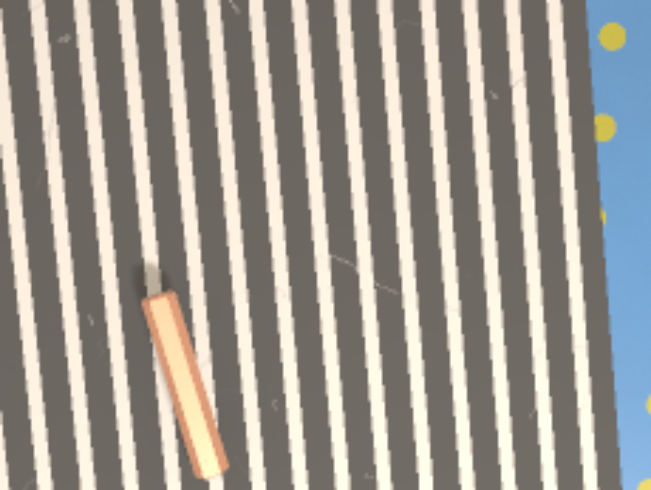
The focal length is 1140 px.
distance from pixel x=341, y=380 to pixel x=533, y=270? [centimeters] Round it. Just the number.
6

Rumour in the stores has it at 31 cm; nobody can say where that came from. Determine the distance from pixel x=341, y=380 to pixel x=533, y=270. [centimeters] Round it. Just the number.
6

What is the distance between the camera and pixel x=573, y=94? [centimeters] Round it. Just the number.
33

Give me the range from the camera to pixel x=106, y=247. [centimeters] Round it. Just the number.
31

